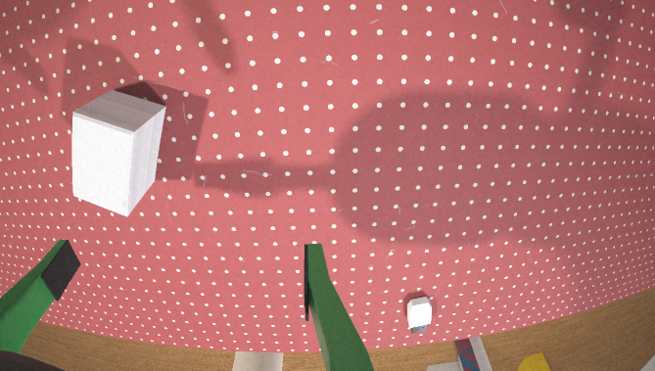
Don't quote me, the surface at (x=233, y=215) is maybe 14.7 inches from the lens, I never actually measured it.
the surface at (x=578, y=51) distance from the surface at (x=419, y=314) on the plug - 7.8 inches.
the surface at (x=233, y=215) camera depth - 7.4 inches.
